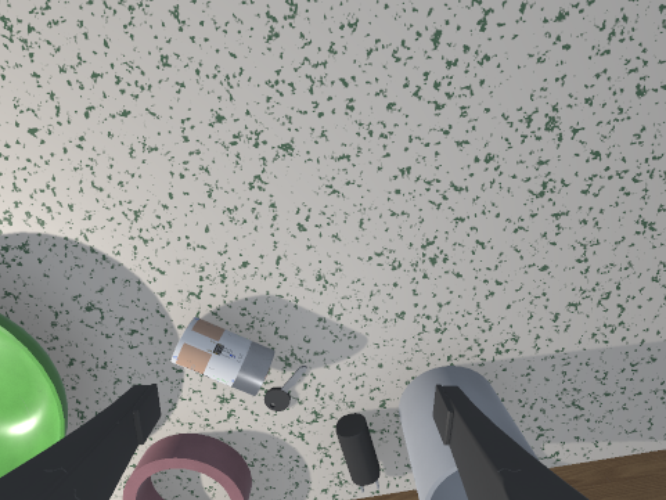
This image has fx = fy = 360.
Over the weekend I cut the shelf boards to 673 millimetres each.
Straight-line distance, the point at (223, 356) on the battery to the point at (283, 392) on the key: 65 millimetres.
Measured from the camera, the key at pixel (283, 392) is 276 millimetres away.
